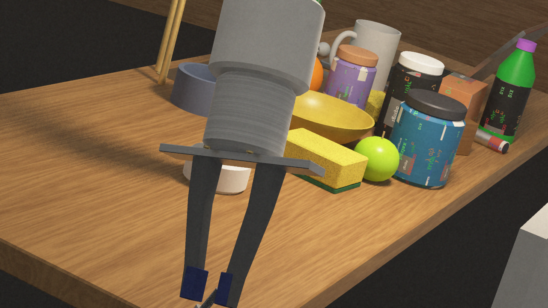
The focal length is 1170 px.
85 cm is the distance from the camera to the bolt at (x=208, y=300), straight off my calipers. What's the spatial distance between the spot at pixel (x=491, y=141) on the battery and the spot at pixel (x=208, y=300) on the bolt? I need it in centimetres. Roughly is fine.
119 cm
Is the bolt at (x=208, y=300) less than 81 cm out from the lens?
Nope
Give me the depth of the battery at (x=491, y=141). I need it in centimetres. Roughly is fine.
196 cm
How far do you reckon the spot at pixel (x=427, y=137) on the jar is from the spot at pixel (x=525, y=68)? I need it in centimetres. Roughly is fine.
43 cm
